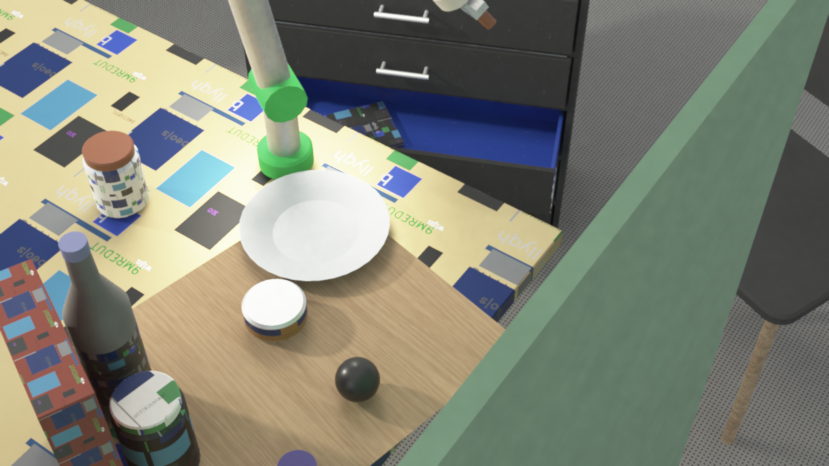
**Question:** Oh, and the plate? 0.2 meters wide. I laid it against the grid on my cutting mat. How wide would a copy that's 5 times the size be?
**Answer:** 1 meter

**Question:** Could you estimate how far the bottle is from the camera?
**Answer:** 1.2 meters

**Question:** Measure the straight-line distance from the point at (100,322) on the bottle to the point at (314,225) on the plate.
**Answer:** 0.4 meters

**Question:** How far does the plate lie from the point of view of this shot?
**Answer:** 1.5 meters

